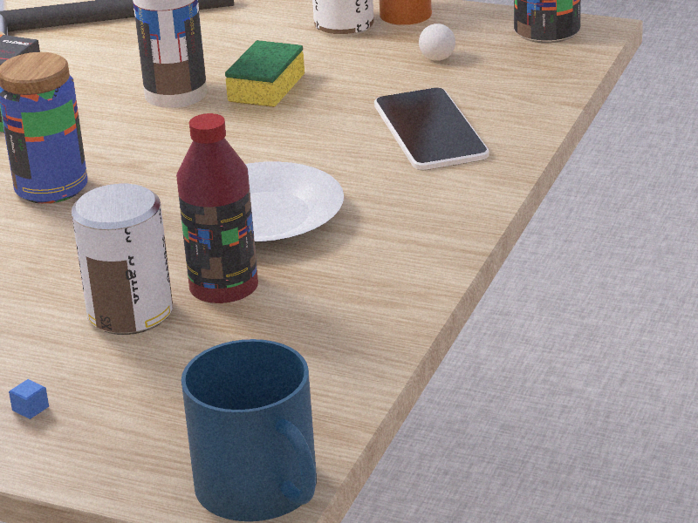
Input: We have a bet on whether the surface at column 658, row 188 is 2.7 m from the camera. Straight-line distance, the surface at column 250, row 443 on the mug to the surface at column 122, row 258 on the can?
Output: About 0.3 m.
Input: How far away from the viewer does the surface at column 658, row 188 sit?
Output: 3.4 m or so.
